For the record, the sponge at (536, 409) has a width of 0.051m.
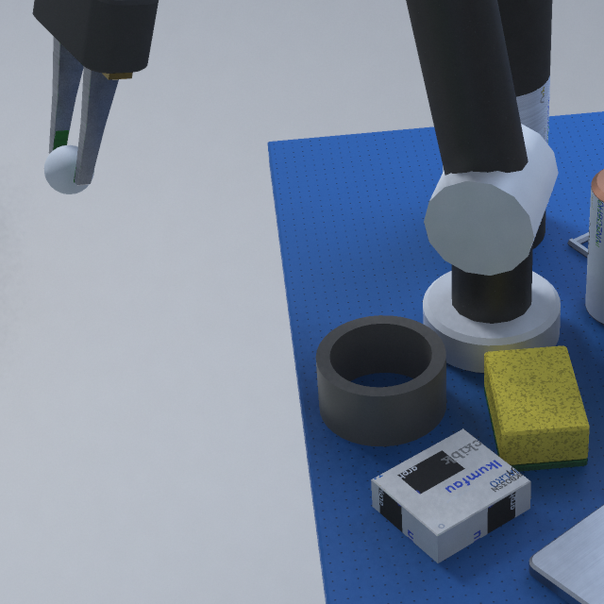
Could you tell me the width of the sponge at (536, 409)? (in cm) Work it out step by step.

Actual span ≈ 5.1 cm (your figure)
So the width is 5.1 cm.
